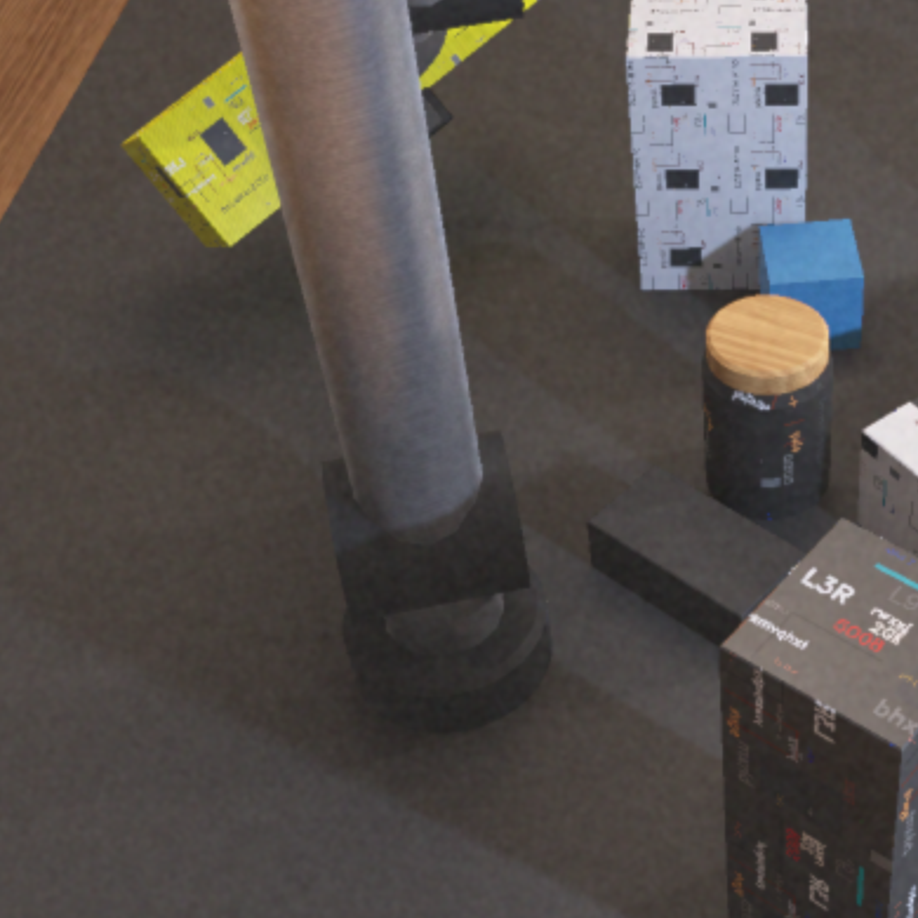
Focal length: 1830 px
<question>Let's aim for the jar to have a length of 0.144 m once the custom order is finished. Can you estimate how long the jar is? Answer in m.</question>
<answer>Roughly 0.111 m.</answer>
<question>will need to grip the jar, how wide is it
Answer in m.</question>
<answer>About 0.06 m.</answer>
